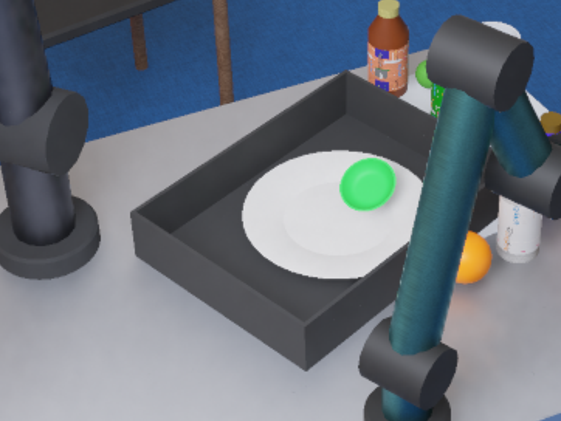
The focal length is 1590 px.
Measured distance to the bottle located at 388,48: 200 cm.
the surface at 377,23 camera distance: 200 cm
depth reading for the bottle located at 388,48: 200 cm
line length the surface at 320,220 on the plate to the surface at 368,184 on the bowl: 8 cm
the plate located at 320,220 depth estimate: 187 cm
